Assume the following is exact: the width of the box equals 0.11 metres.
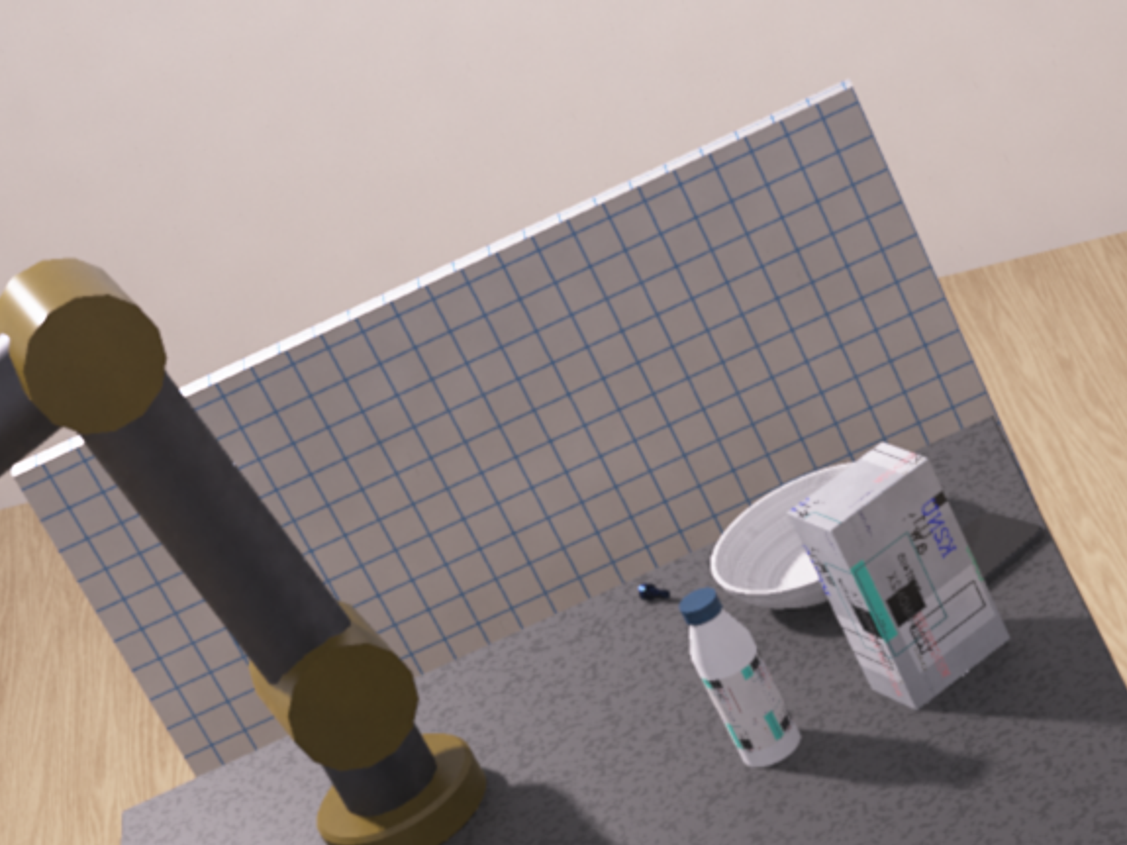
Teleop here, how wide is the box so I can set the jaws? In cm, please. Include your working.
Physical span = 11.0 cm (your figure)
There's nothing to calculate: the width is 11.0 cm.
